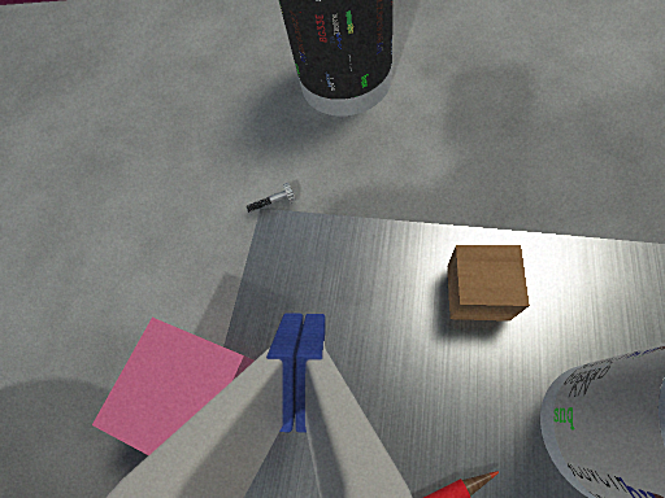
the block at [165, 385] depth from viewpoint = 6 inches
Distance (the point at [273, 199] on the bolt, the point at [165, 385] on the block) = 5 inches
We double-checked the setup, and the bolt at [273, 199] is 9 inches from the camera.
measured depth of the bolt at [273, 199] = 9 inches
